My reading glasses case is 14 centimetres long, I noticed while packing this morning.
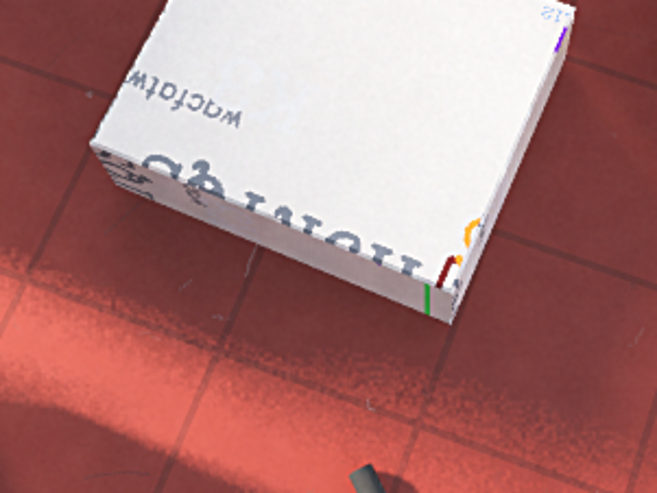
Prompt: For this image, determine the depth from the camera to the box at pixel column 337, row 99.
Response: 30.3 centimetres

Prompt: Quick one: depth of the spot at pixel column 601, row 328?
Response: 31.3 centimetres

